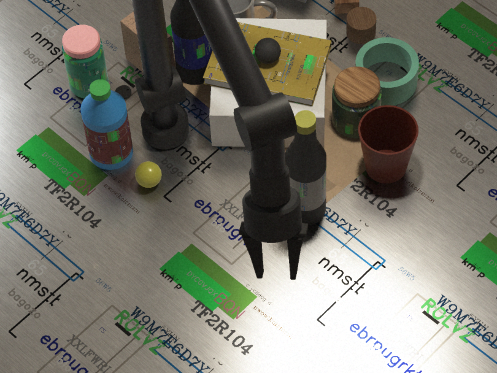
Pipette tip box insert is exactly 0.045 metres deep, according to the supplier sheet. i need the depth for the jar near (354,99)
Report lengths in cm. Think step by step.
Actual span ≈ 11.1 cm
Endpoints: (356, 66), (356, 137)
Span in pixels = 137 − 66 = 71 px
Focal length ≈ 1670 px
Depth = focal length × actual span ÷ span in pixels = 1670 × 11.1 ÷ 71 = 261.1 cm
